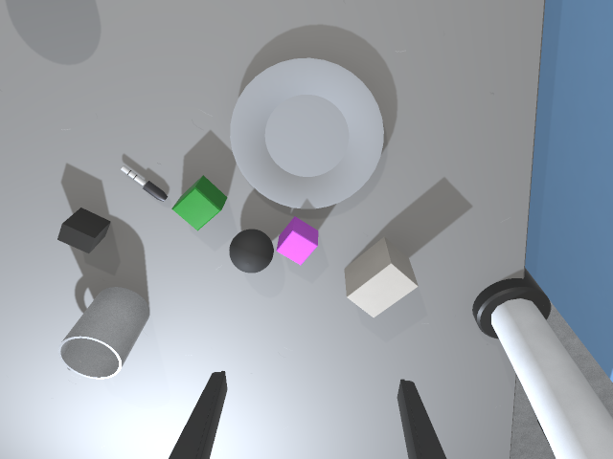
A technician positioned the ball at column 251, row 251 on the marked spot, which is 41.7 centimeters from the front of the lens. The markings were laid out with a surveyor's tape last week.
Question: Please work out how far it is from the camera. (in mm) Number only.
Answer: 417

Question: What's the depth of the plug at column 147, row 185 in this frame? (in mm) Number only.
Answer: 421

